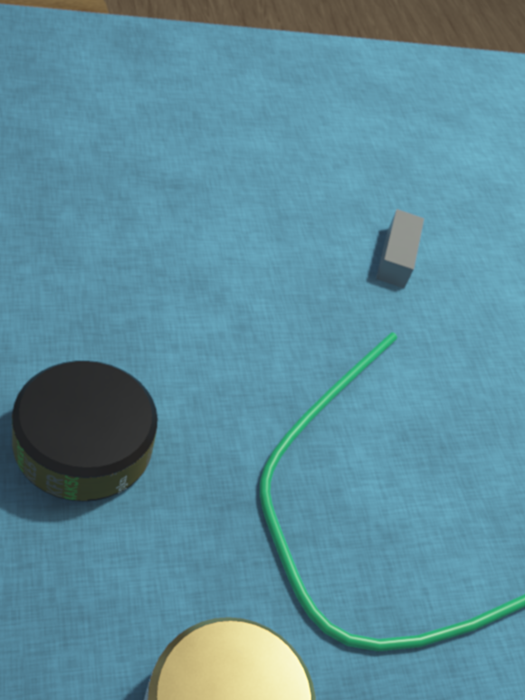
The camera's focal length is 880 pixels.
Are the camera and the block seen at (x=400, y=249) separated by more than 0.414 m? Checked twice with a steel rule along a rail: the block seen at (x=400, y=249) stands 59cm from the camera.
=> yes
